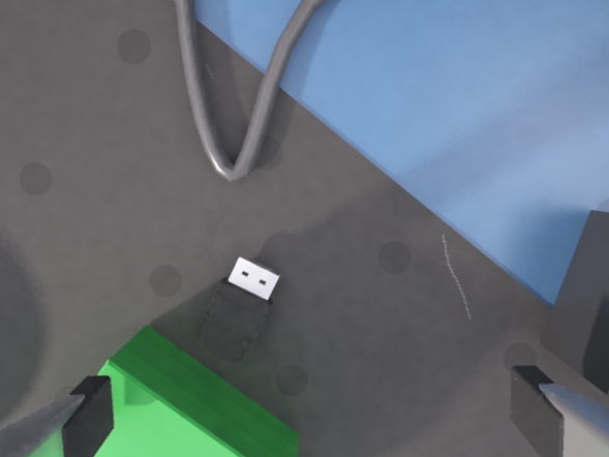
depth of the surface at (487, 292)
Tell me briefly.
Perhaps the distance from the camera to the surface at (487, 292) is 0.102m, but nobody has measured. Maybe 0.188m.
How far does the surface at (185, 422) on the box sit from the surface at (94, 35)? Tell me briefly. ~0.122m
